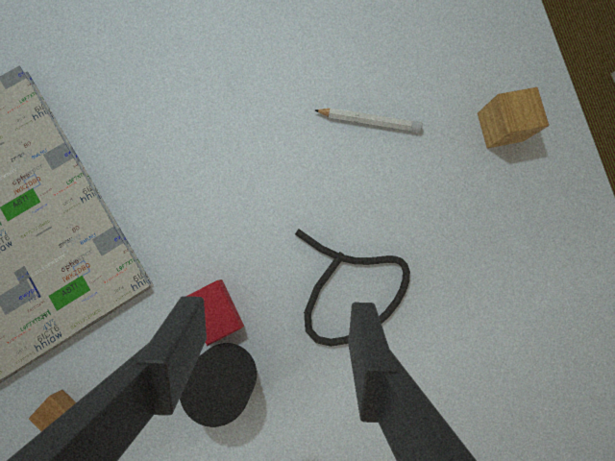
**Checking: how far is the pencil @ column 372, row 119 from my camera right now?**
31 centimetres, roughly.

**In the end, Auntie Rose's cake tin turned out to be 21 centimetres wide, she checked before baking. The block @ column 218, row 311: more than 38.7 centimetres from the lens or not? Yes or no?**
No.

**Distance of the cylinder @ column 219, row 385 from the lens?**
Around 25.1 centimetres.

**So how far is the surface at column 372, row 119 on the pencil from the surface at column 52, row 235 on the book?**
Roughly 29.4 centimetres.

